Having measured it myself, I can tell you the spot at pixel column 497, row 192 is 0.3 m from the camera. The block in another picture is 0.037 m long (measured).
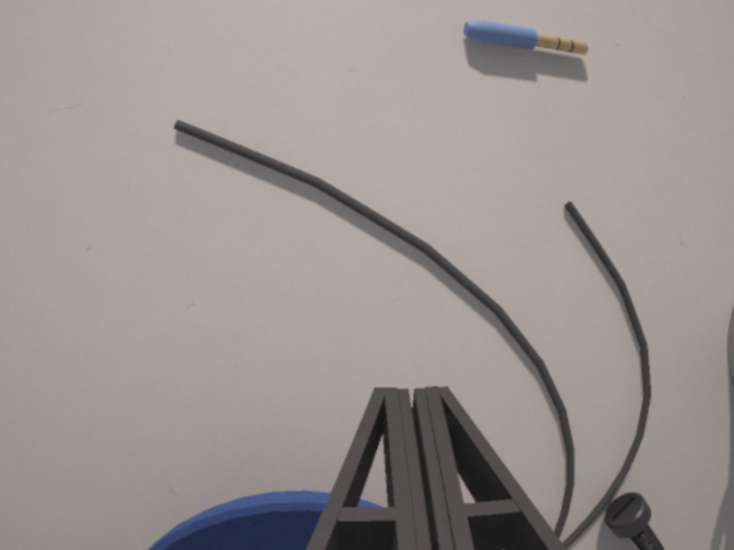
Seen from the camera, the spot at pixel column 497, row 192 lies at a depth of 0.3 m.
